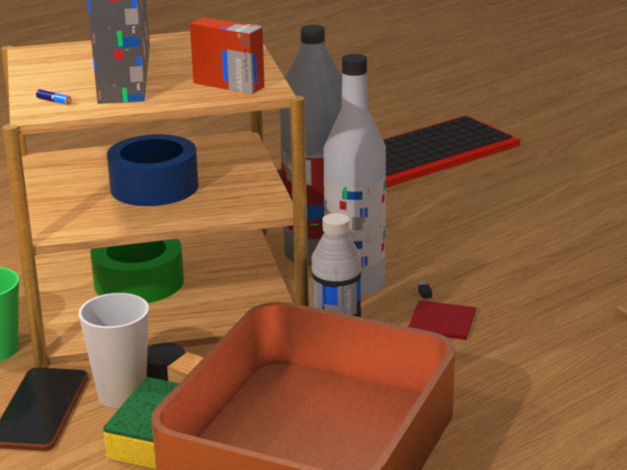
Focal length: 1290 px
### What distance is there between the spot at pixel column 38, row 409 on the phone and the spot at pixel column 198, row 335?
~22cm.

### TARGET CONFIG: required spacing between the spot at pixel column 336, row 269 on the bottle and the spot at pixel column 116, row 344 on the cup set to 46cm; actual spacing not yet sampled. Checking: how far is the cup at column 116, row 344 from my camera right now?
~136cm.

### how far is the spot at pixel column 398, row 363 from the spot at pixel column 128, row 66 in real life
~44cm.

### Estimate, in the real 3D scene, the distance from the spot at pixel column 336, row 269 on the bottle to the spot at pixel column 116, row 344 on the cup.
~26cm.

